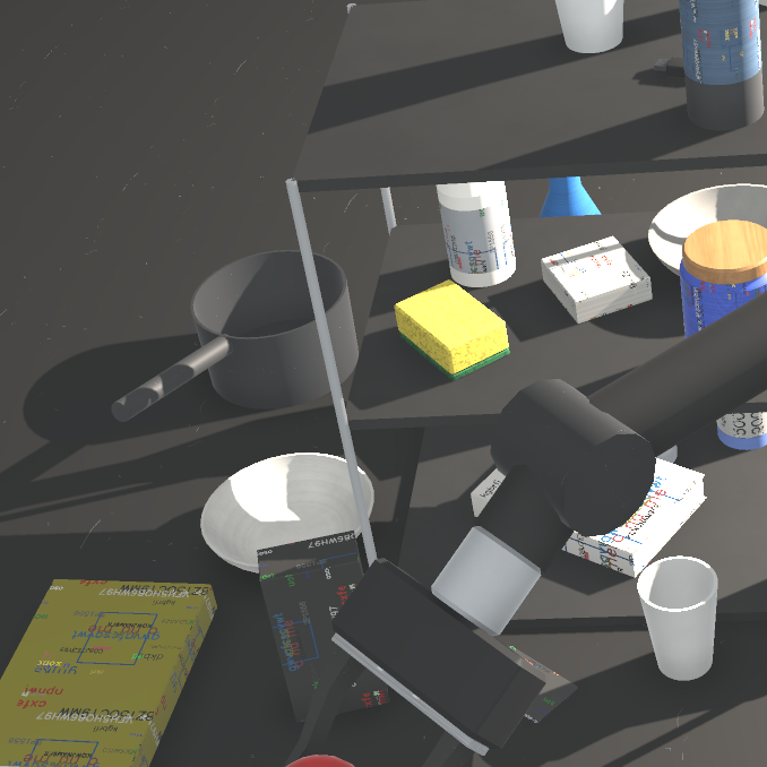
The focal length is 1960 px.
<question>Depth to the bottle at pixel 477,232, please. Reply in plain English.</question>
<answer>Somewhere near 1.77 m.</answer>
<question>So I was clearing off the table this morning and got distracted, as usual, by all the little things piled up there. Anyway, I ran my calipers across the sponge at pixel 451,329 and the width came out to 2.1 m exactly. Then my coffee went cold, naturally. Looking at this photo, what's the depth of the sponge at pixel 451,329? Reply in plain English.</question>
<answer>1.7 m, roughly.</answer>
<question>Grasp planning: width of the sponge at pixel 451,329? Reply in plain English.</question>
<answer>2.1 m can't be right. It looks like about 0.07 m.</answer>
